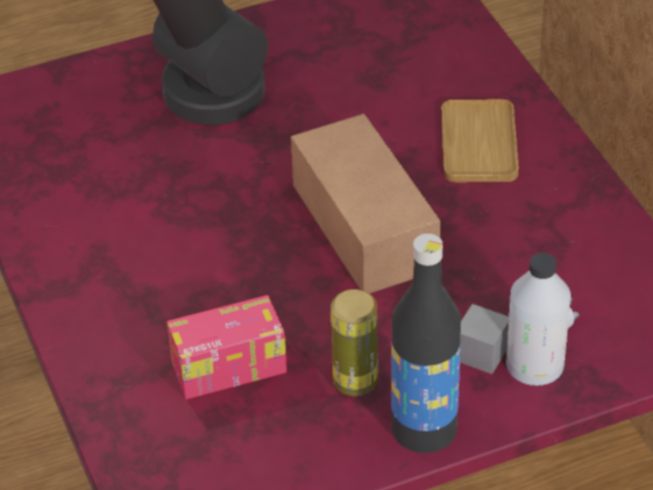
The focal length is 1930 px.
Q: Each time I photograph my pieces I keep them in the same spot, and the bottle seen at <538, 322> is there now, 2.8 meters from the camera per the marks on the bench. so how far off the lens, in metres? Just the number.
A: 2.8
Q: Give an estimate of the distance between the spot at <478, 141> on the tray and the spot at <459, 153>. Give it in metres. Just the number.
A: 0.05
